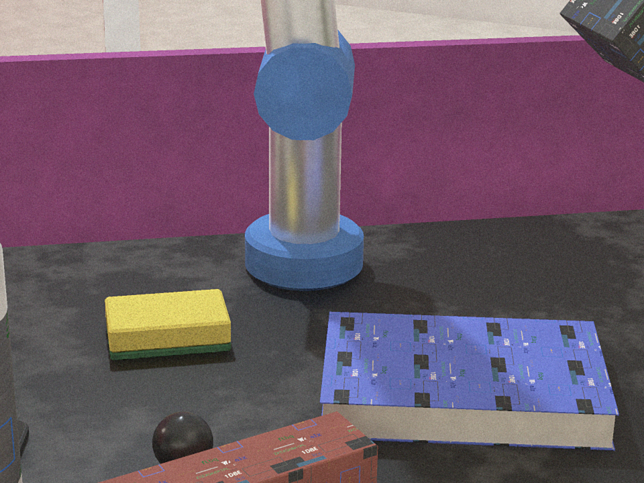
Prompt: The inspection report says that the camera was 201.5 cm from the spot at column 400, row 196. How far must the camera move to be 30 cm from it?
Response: Going by the figure you gave, it's 171.5 cm.

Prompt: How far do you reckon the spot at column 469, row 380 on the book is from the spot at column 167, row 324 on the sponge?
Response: Straight line: 32 cm.

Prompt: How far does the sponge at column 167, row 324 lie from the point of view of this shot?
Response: 143.1 cm.

